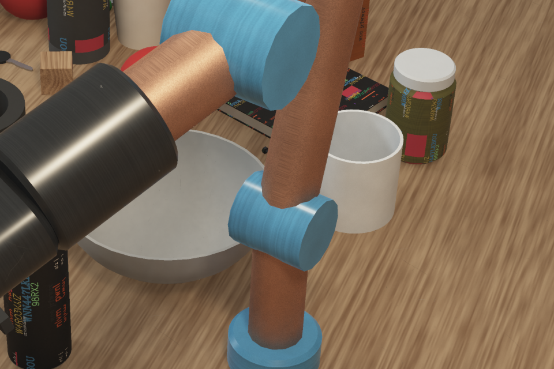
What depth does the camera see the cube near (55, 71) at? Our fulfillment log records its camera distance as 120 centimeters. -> The depth is 120 centimeters.
